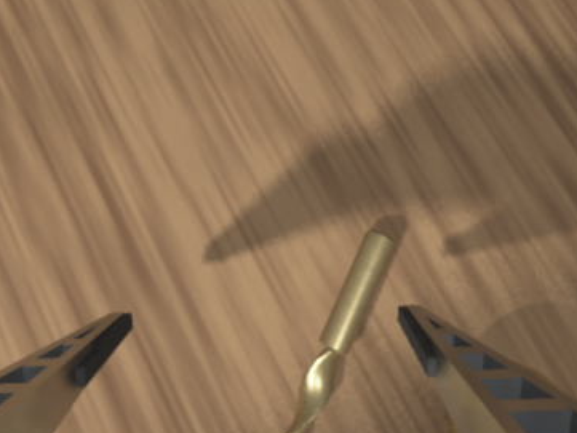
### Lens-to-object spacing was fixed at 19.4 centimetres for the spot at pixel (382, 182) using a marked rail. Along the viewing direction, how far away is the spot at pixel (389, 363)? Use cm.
The depth is 18.4 centimetres.

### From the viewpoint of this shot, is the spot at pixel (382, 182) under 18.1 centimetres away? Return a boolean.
false

